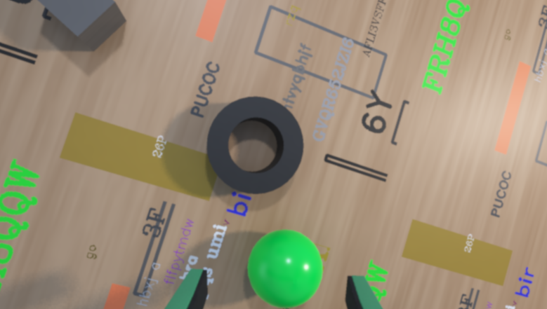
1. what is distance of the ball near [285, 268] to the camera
About 17 cm
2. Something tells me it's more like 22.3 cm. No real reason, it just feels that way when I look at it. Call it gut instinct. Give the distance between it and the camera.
About 17 cm
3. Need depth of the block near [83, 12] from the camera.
About 16.6 cm
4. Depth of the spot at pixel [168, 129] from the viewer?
About 19.8 cm
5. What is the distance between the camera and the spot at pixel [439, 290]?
About 23.5 cm
